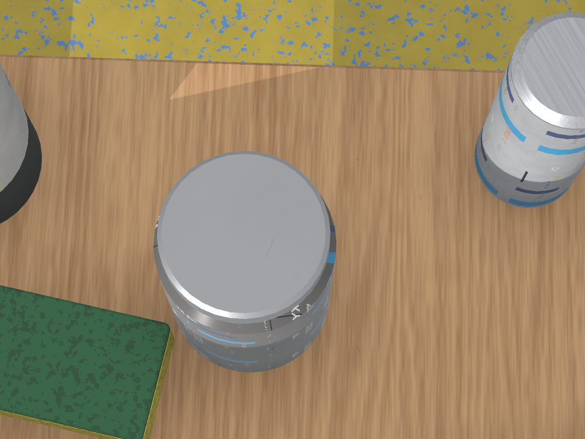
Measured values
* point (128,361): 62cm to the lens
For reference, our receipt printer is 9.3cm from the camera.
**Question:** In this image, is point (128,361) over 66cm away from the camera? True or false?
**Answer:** False.

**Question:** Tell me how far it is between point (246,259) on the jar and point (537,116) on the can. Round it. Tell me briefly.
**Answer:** I get 13cm.

